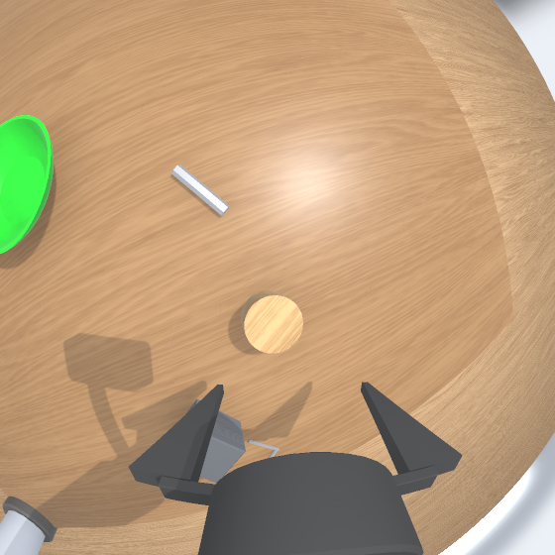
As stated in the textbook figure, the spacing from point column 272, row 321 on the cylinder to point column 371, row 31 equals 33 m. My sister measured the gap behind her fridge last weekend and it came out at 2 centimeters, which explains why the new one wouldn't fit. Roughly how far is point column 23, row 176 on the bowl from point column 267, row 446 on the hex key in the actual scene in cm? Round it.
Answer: 32 centimeters.
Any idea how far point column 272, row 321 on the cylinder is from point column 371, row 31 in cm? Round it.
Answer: It looks closer to 33 centimeters, so I'd double-check that 33 m.
